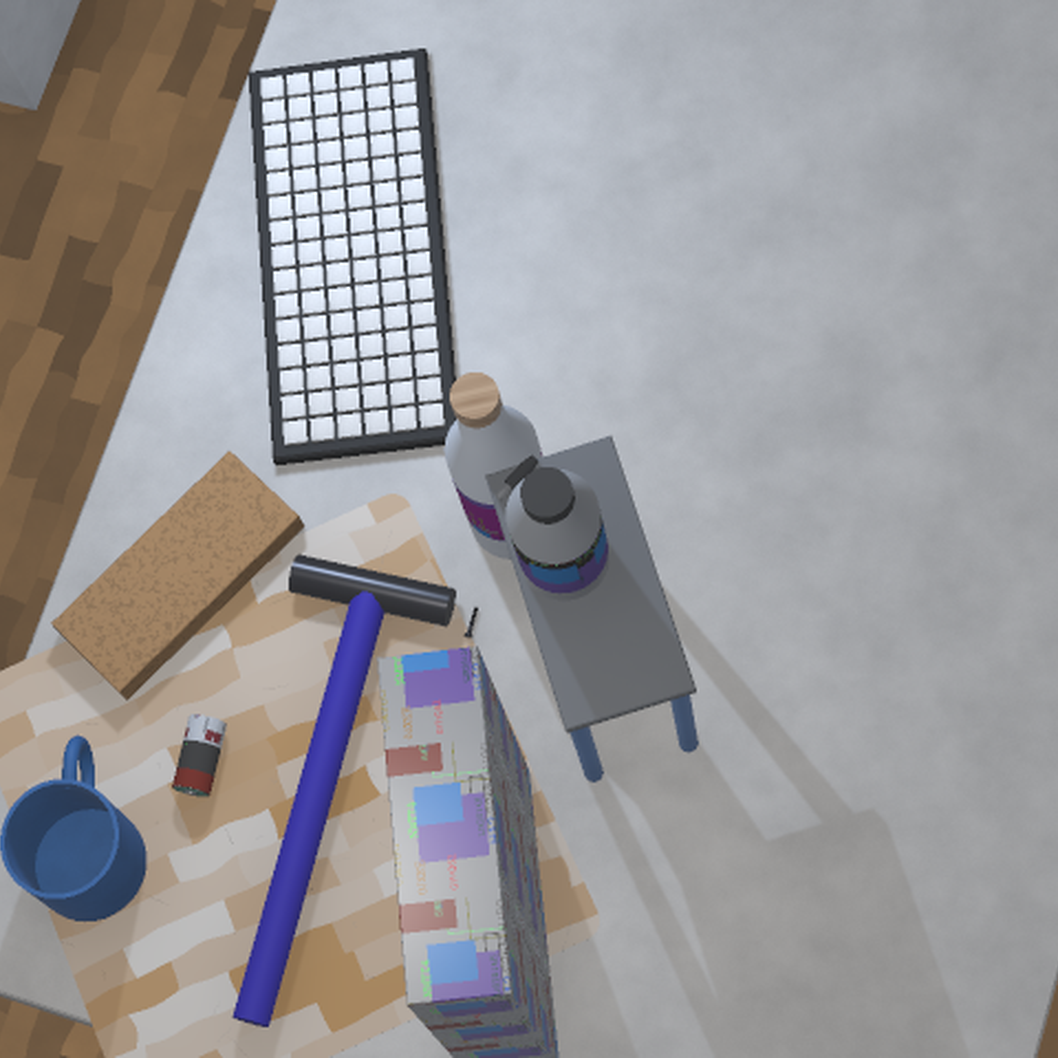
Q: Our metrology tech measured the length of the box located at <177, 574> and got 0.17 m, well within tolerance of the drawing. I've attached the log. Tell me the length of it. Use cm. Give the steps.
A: Real size ≈ 17.0 cm, as given
Answer: 17.0 cm
